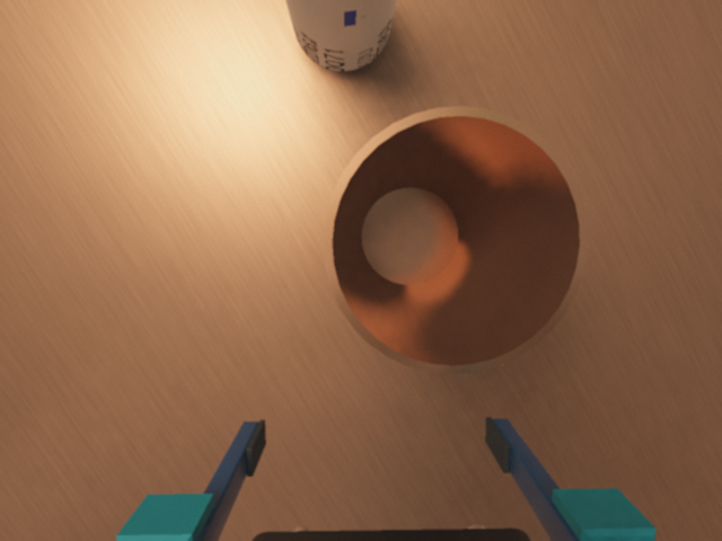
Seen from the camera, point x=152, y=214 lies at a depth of 0.24 m.
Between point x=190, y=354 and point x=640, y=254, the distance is 0.273 m.
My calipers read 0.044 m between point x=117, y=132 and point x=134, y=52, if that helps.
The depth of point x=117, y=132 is 0.234 m.
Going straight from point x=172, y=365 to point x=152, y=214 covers 0.088 m.
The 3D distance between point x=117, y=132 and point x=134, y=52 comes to 0.044 m.
